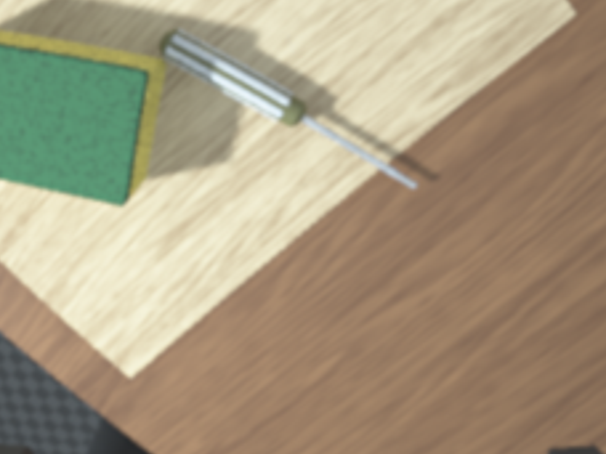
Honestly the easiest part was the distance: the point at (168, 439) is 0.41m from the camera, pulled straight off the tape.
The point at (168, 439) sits 0.41m from the camera.
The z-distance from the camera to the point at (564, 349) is 0.374m.
